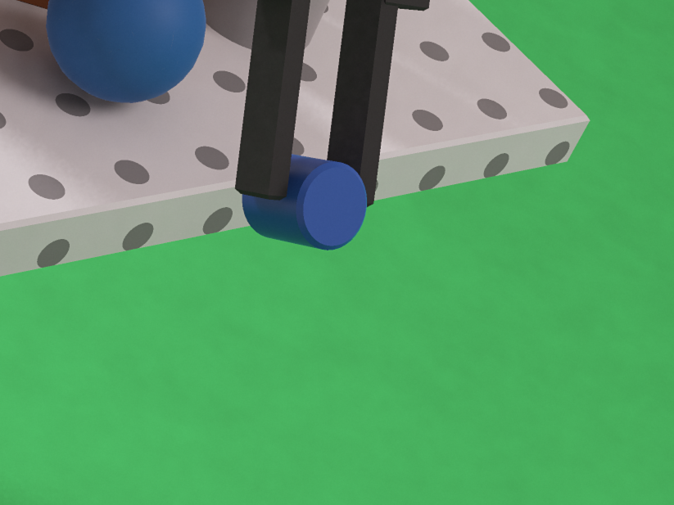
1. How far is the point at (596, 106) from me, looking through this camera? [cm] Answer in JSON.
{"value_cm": 289.3}
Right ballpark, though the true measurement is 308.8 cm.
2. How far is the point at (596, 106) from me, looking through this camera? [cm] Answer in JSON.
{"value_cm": 308.8}
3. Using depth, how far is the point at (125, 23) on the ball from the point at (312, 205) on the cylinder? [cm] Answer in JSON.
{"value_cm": 34.8}
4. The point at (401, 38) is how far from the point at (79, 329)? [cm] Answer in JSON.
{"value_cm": 113.6}
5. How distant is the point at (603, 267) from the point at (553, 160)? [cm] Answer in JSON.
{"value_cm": 151.6}
